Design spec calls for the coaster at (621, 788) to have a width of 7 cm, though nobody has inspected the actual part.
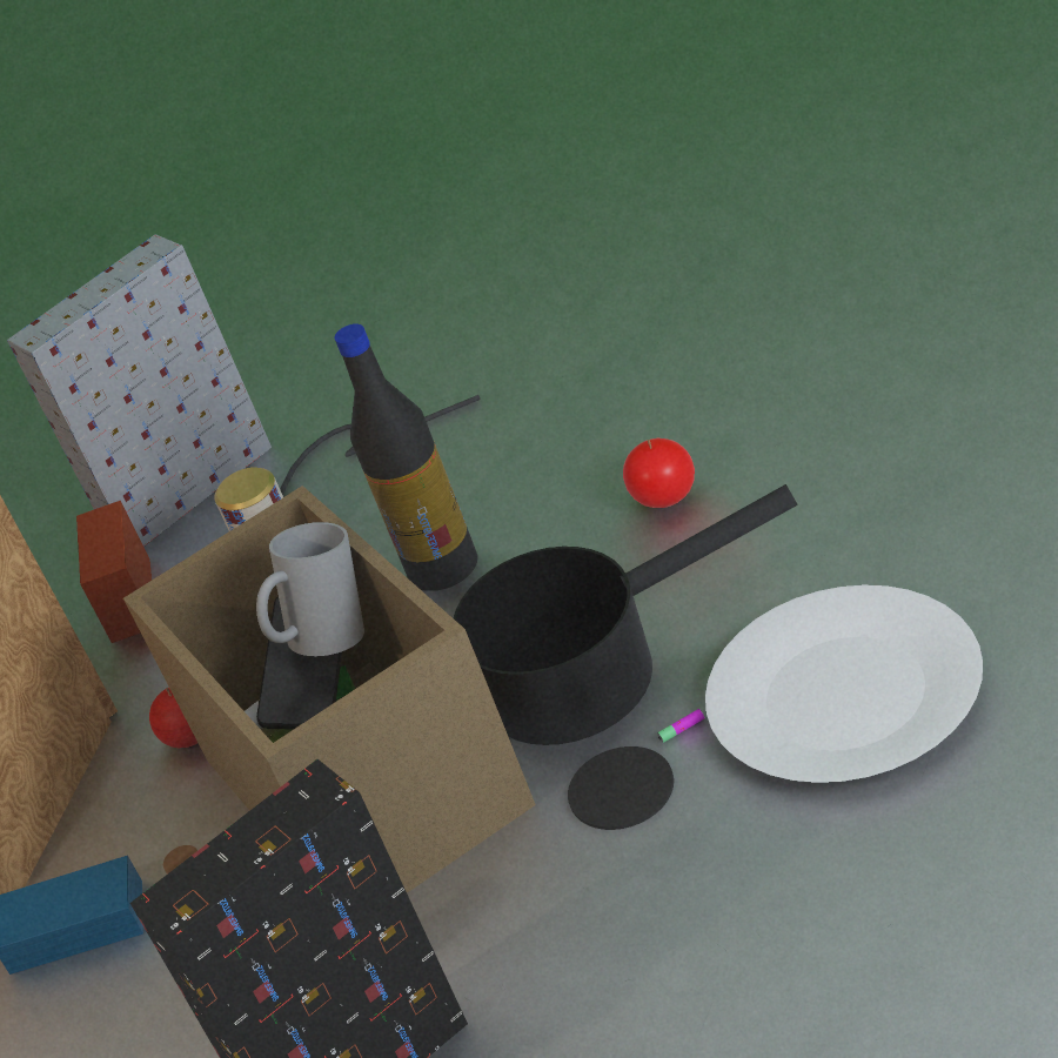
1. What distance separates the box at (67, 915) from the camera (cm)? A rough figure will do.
208
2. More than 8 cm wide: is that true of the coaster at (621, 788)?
yes
